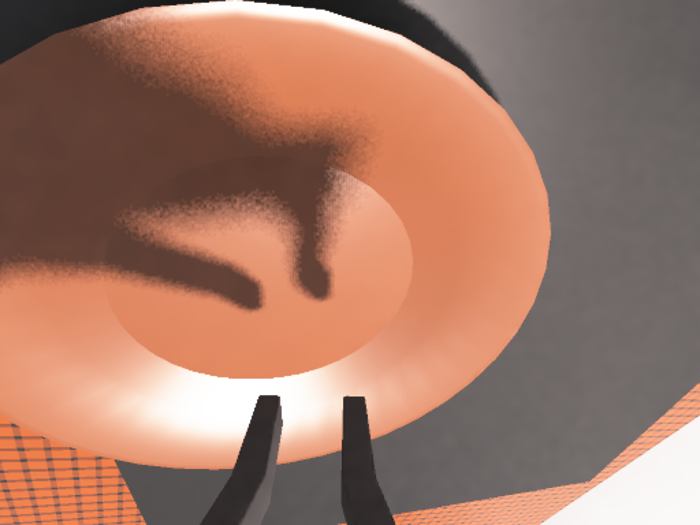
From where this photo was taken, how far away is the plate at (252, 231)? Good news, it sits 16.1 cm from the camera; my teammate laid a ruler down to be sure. 16.1 cm.
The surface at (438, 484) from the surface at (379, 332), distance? 24.4 cm.
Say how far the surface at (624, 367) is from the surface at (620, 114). 21.2 cm.
